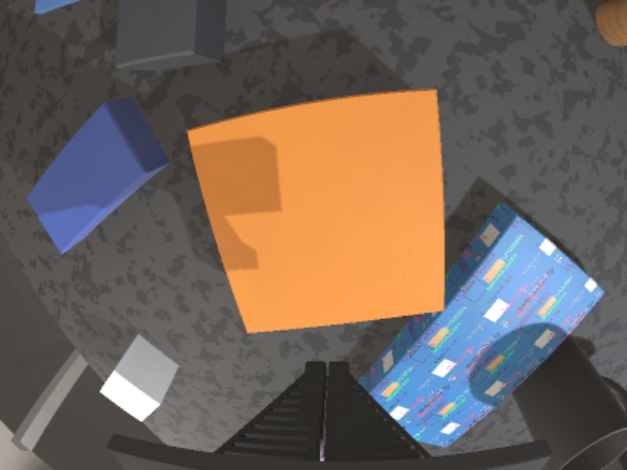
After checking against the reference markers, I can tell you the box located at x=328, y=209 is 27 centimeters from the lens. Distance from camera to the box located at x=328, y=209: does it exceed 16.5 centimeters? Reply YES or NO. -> YES.
